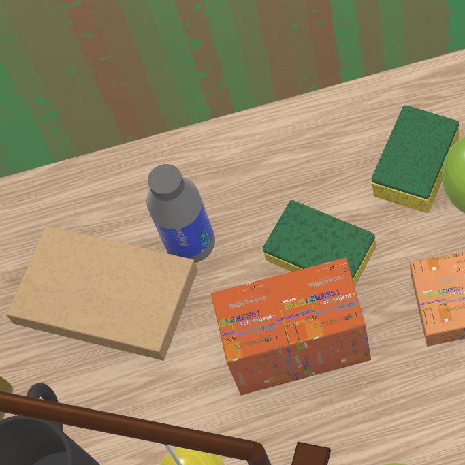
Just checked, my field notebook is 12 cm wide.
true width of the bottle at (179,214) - 4.7 cm
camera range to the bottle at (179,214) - 118.1 cm
